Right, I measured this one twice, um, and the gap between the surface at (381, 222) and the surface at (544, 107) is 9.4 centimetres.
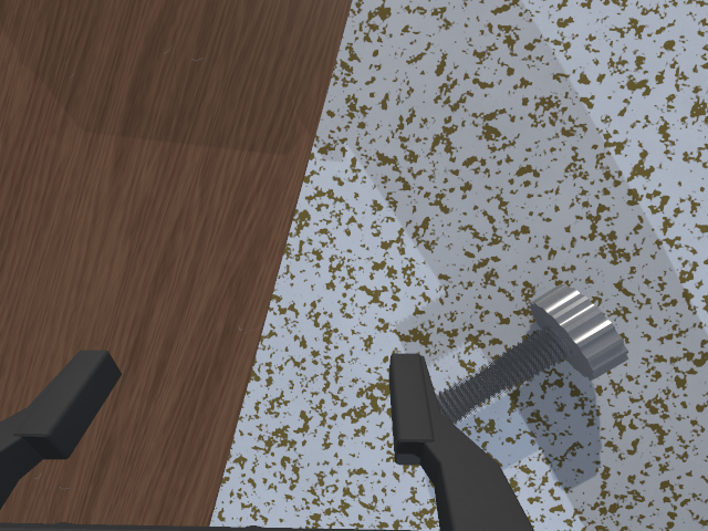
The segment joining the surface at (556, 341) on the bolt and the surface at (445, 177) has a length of 8.9 centimetres.
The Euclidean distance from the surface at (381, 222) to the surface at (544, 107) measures 9.4 centimetres.
